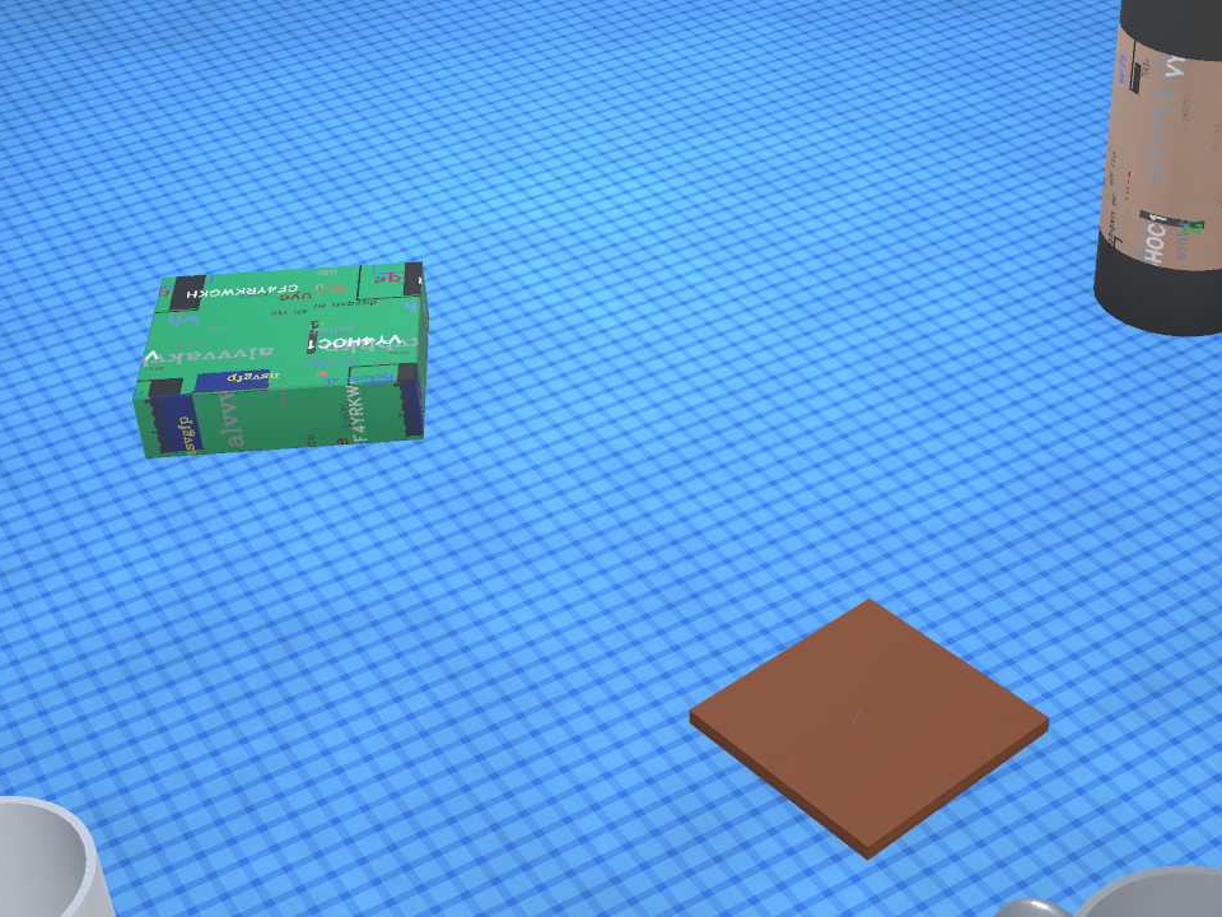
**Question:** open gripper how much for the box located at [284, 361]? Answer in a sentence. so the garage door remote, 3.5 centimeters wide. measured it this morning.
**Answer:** The span of the box located at [284, 361] from edge to edge is 13.6 centimeters.

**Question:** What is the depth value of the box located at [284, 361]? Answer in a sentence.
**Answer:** The z-distance from the camera to the box located at [284, 361] is 98.6 centimeters.

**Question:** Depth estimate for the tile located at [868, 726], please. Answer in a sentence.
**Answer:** The camera is separated from the tile located at [868, 726] by 82 centimeters.

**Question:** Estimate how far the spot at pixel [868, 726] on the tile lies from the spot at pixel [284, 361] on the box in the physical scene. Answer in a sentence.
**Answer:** Measured point to point, the spot at pixel [284, 361] on the box and the spot at pixel [868, 726] on the tile are 35.6 centimeters apart.

